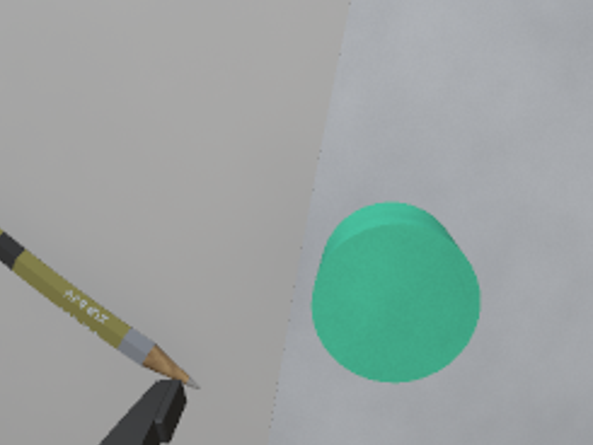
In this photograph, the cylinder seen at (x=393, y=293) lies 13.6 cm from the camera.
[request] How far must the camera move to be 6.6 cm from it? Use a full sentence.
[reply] Going by the figure you gave, it's 7 cm.
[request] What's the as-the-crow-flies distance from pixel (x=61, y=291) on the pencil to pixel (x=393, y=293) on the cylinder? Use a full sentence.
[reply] As the crow flies, pixel (x=61, y=291) on the pencil to pixel (x=393, y=293) on the cylinder is 10.9 cm.
